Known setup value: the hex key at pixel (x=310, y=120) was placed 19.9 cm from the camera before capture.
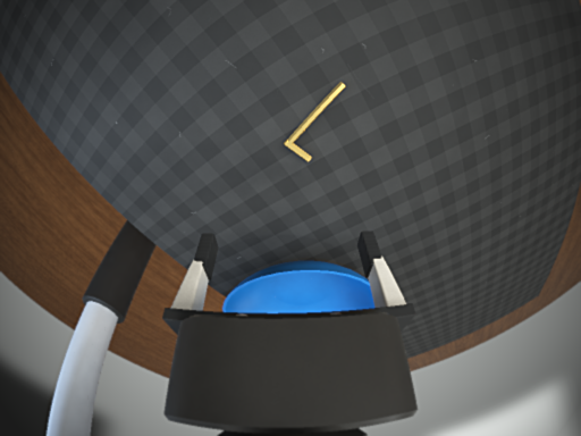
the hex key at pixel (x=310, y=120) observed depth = 19.9 cm
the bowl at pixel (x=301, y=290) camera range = 35.5 cm
